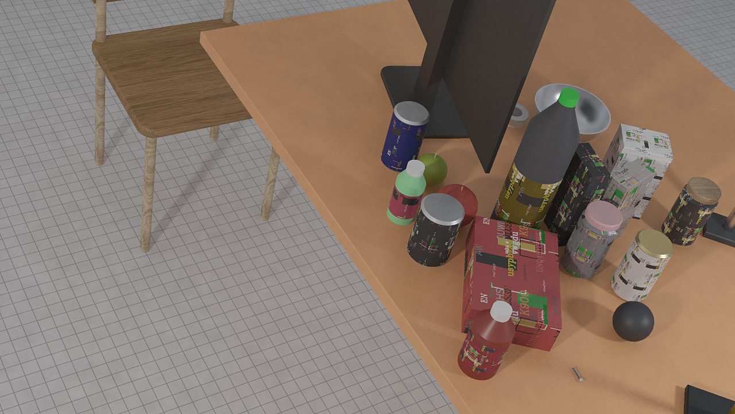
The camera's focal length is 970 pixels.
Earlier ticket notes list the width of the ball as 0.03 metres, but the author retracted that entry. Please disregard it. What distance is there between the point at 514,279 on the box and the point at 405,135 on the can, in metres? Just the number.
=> 0.34
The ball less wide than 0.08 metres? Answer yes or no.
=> Yes.
